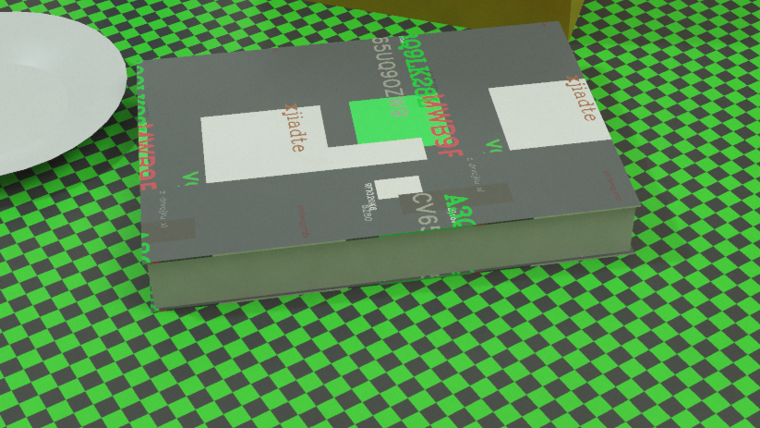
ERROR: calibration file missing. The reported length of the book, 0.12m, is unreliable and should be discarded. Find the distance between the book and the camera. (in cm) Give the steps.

Physical size ~ 23.6 cm
Edge pixels: (140, 187), (607, 130)
Size in pixels = sqrt((607 - 140)**2 + (187 - 130)**2) = 470 px
Focal length ~ 1370 px
Distance from the camera = focal length * physical size / size in pixels = 1370 * 23.6 / 470 = 68.8 cm
